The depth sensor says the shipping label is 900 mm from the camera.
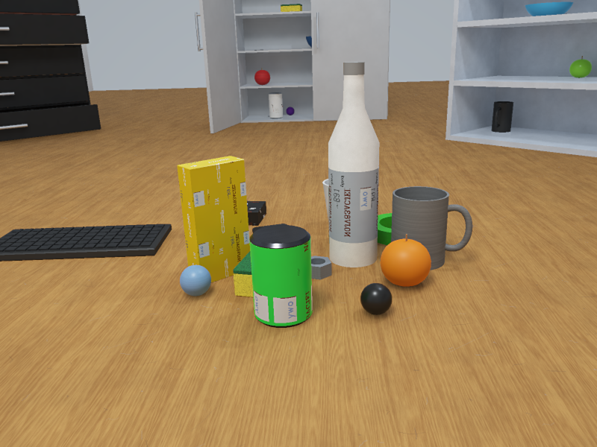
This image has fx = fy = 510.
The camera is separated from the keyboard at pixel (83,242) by 875 mm.
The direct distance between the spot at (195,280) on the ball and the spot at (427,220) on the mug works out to 340 mm.
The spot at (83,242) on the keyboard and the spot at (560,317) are 742 mm apart.
